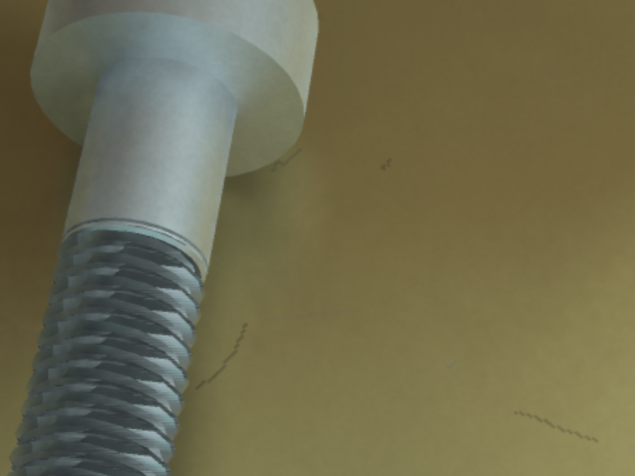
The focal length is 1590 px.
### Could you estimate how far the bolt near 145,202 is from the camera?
19.8 cm

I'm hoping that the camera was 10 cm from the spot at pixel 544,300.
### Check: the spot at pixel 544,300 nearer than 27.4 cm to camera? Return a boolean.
True

